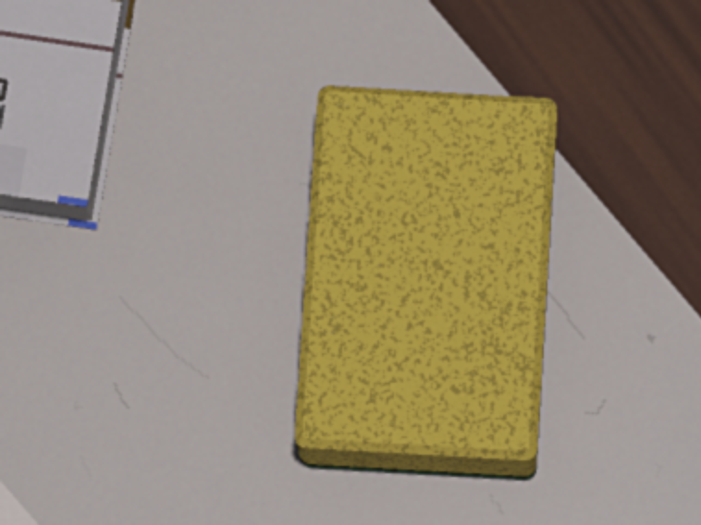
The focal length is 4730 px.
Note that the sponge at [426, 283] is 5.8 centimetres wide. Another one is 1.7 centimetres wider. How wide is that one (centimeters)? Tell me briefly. That comes to 7.5 centimetres.
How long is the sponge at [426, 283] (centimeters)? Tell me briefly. The longest visible dimension of the sponge at [426, 283] is 9.3 centimetres.
